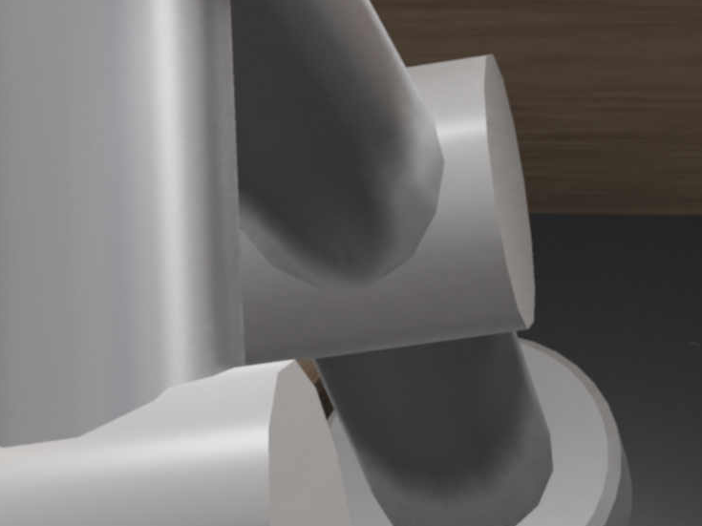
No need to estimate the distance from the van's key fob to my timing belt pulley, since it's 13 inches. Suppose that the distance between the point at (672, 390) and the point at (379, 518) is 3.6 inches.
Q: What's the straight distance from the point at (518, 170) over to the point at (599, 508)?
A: Roughly 4.4 inches.
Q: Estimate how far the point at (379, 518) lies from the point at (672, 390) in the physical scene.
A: 3.6 inches.
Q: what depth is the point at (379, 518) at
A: Roughly 31.4 inches.
